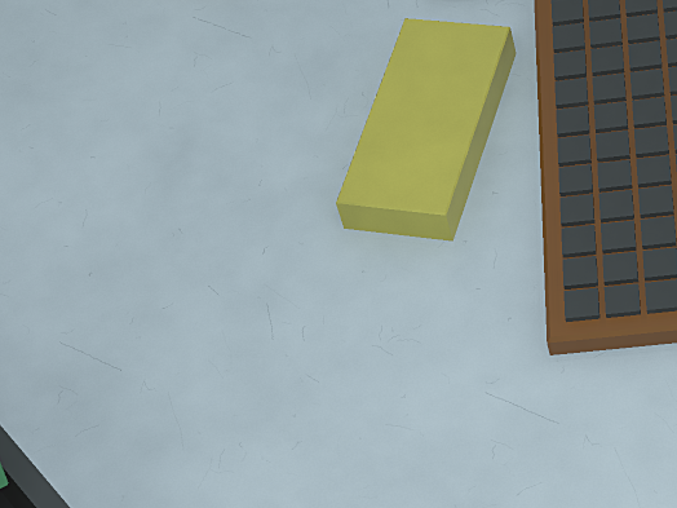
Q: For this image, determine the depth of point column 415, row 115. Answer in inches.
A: 49 inches.
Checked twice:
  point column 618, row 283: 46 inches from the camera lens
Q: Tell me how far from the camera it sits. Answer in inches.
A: 46 inches.
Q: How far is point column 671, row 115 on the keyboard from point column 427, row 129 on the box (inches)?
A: 5 inches.
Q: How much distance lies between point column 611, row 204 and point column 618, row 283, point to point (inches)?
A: 2 inches.
